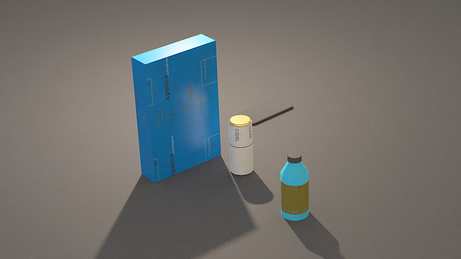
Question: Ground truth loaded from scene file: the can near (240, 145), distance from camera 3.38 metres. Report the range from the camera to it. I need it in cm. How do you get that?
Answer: Depth = 338.0 cm (your figure)
There's nothing to calculate: the depth is 338.0 cm.
